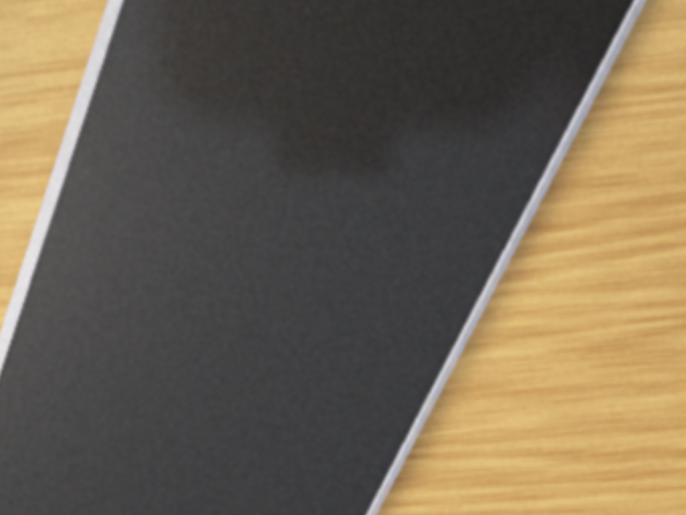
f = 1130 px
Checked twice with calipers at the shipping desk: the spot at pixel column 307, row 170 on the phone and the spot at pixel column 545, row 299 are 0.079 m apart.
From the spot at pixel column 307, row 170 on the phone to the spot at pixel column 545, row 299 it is 0.079 m.
